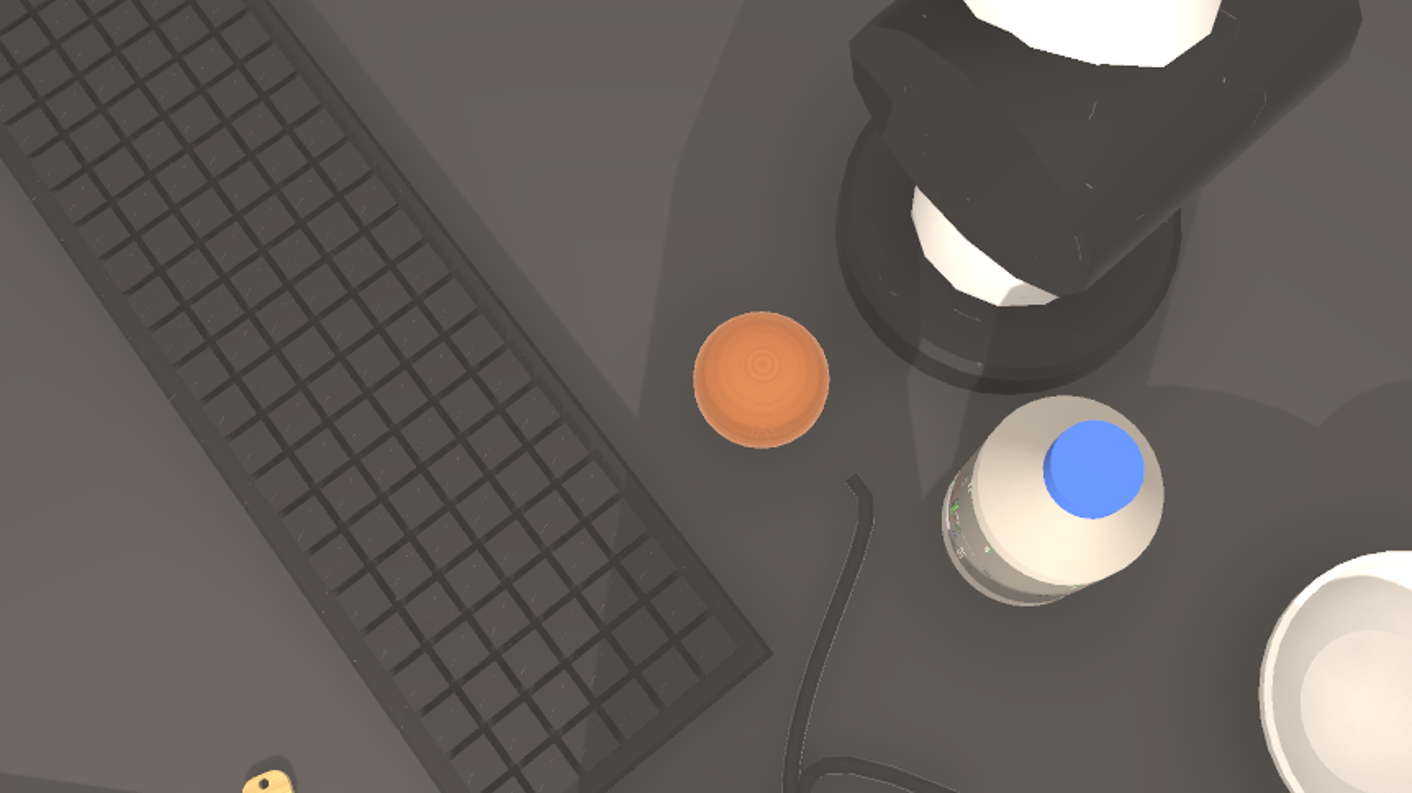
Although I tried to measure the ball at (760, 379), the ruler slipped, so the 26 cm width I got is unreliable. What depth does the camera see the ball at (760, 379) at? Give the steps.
Real size ~ 5.1 cm
Edge pixels: (713, 331), (808, 426)
Size in pixels = sqrt((808 - 713)**2 + (426 - 331)**2) = 134 px
Focal length ~ 1680 px
Depth = focal length * real size / size in pixels = 1680 * 5.1 / 134 = 63.9 cm
